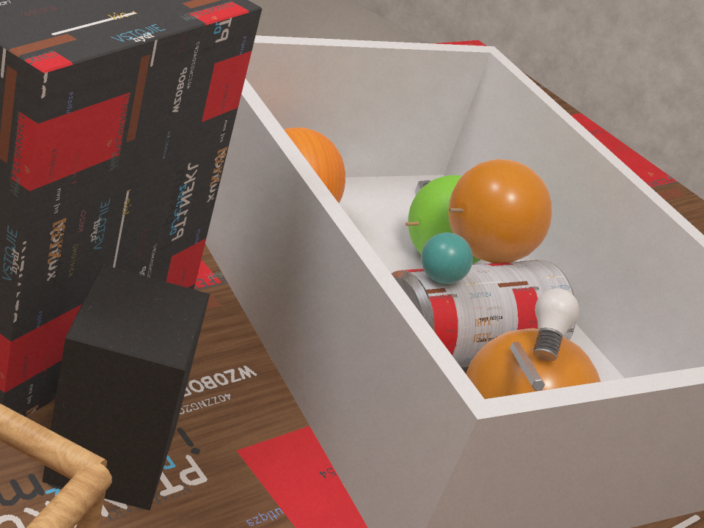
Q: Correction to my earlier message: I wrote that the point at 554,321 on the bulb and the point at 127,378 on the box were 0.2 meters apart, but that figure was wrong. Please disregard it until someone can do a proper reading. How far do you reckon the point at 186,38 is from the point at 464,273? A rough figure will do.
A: approximately 0.23 meters
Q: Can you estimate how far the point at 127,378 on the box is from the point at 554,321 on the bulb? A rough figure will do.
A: approximately 0.24 meters
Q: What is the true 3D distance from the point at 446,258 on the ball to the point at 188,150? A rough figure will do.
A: approximately 0.17 meters
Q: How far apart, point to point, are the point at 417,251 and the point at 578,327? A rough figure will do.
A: approximately 0.13 meters
